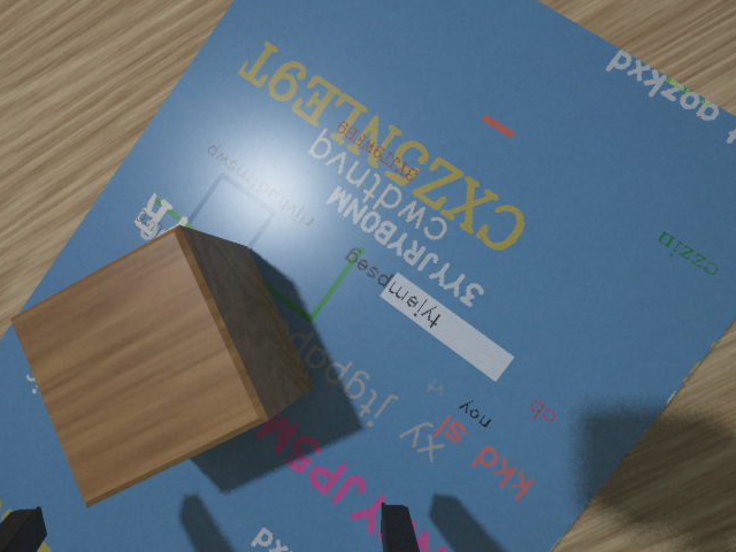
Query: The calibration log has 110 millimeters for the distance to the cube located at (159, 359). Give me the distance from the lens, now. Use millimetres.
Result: It's 110 millimeters away.
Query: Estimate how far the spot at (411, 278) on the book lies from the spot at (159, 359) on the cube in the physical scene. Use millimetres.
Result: It comes to 72 millimeters.
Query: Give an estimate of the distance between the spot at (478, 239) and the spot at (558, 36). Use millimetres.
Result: I get 61 millimeters.
